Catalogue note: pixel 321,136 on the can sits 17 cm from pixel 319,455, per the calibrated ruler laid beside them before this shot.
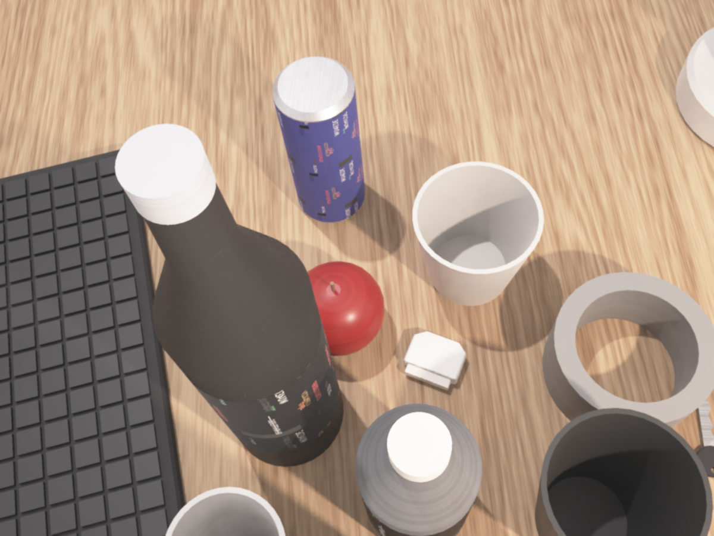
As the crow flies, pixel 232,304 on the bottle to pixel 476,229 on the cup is 23 cm.
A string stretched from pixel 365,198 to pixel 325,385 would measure 17 cm.
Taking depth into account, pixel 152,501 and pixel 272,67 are 30 cm apart.
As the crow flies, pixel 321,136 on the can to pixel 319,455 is 17 cm.
